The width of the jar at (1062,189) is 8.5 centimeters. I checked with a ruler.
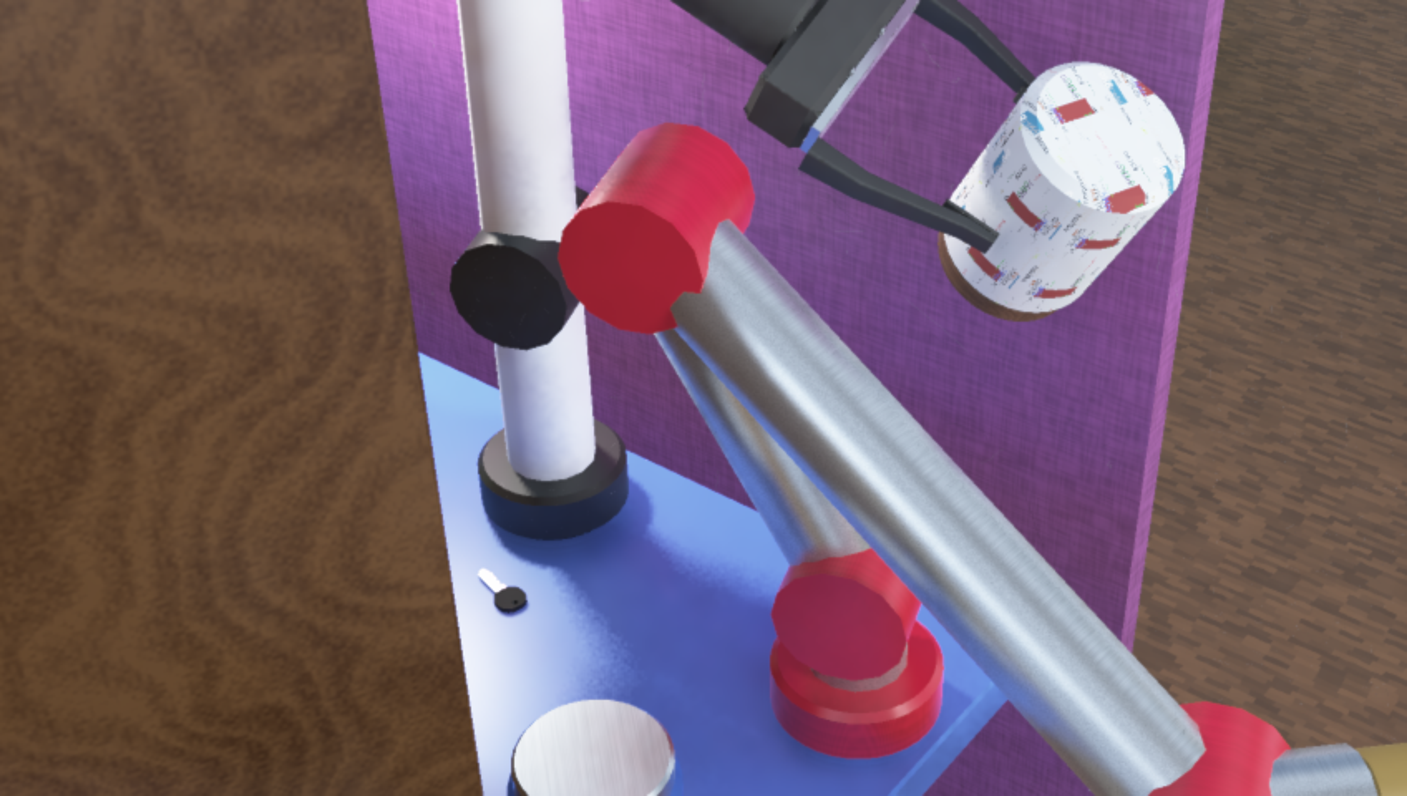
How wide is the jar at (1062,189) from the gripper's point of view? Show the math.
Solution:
Physical size ≈ 8.5 cm, as given
Answer: 8.5 cm
